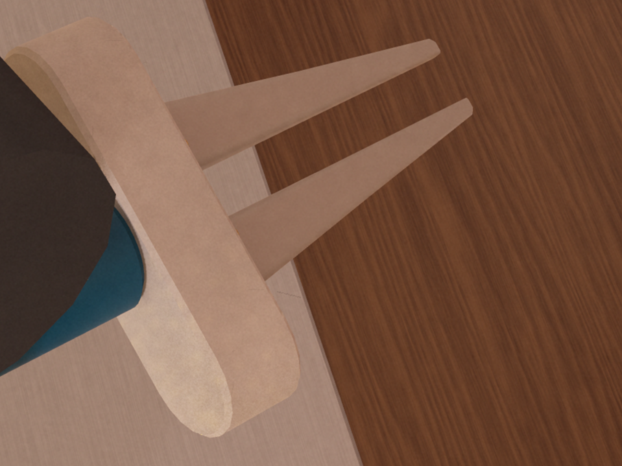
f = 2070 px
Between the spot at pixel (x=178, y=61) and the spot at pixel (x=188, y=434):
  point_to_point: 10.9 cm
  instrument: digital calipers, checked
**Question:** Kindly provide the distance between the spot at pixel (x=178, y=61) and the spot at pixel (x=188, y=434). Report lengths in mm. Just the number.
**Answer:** 109

